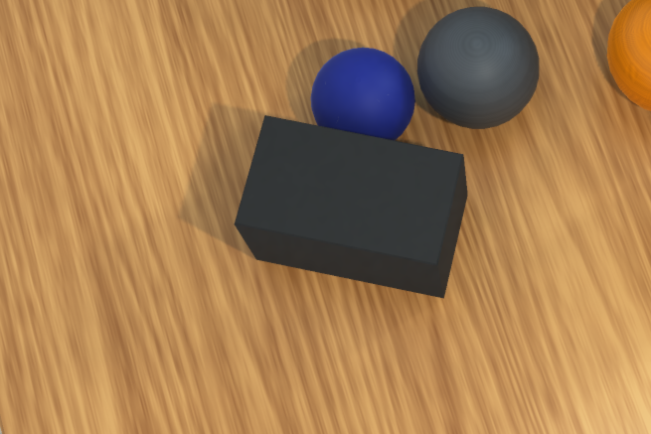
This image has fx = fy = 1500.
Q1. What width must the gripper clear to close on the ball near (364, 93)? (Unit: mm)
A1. 55

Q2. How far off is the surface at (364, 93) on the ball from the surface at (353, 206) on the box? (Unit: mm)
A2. 68

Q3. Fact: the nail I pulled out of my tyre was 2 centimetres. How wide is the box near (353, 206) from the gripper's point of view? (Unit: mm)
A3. 113

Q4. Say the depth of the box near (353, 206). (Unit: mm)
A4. 752

